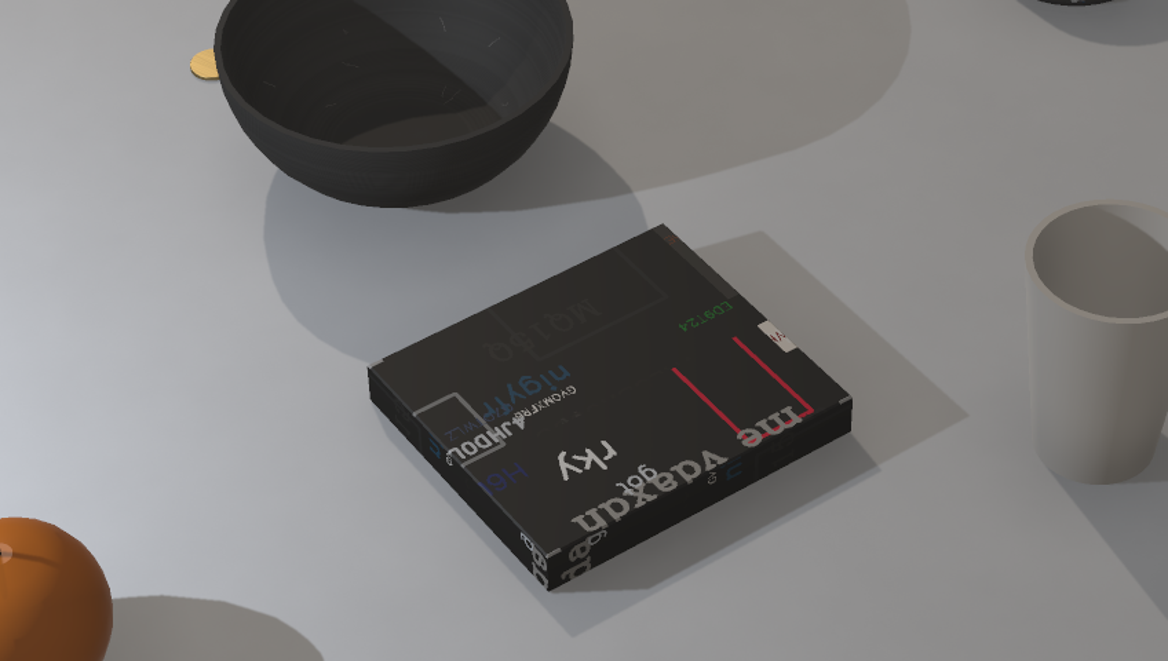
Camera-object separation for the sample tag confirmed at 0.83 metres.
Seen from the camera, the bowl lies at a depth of 1.41 metres.
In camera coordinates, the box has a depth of 1.24 metres.
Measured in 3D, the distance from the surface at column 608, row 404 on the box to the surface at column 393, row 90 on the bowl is 0.24 metres.
